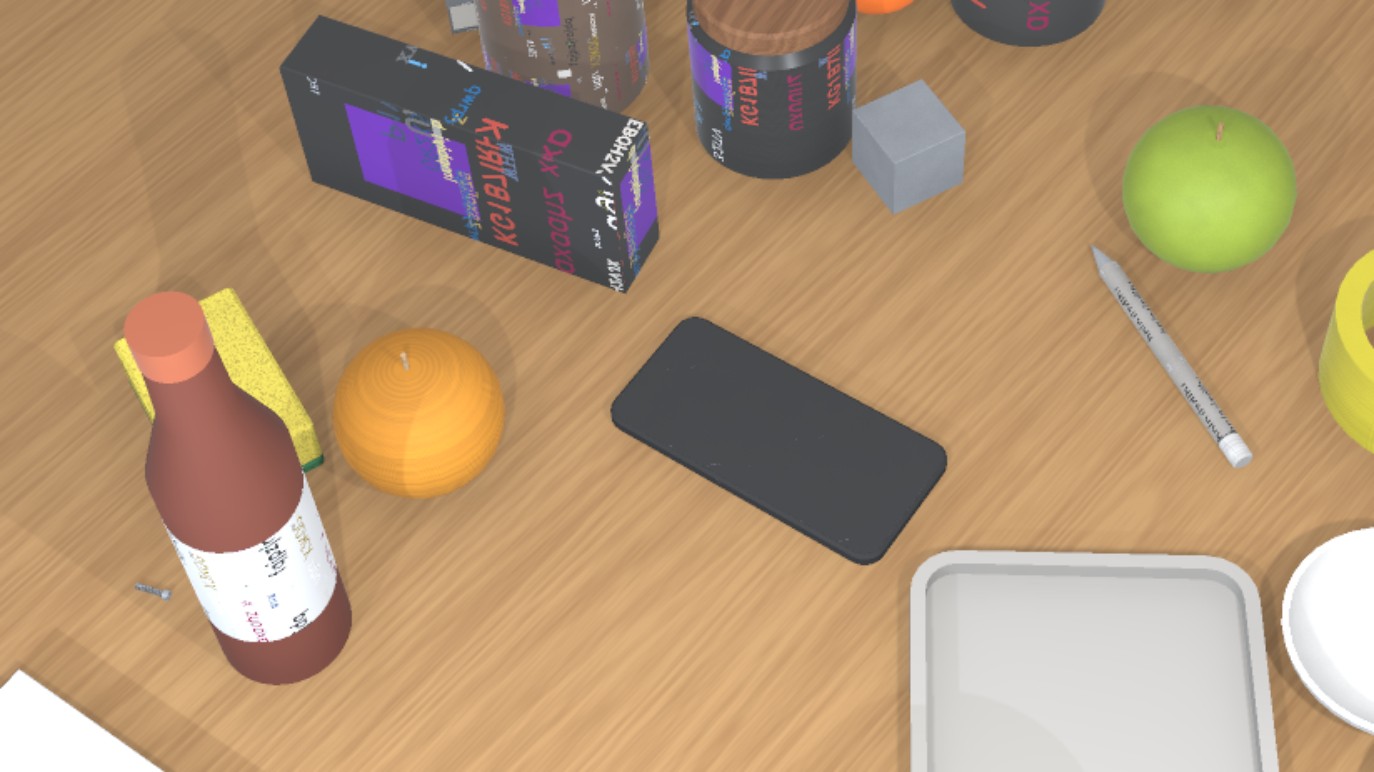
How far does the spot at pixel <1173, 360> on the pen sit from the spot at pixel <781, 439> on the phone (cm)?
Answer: ~18.6 cm
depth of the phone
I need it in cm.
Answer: ~105.8 cm
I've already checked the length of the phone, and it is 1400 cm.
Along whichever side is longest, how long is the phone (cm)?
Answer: That 1400 cm doesn't fit this picture. I'd estimate 14.8 cm.
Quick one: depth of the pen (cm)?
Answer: ~106.4 cm
